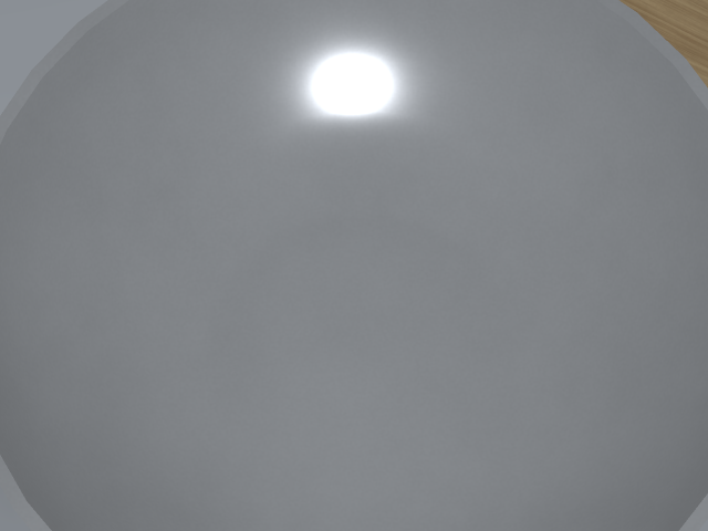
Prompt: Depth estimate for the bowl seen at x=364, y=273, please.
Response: 512 millimeters

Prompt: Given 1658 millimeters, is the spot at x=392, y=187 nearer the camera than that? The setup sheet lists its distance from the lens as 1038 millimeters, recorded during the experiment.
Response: yes

